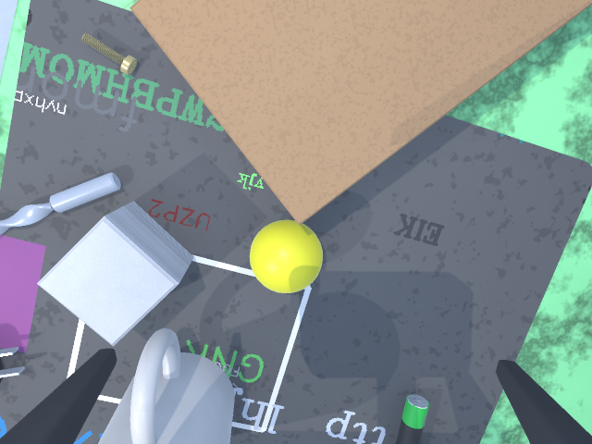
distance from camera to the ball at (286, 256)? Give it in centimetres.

20

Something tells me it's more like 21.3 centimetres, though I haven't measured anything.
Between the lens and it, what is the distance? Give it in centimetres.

20

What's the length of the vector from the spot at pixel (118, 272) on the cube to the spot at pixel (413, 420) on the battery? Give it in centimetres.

19.9

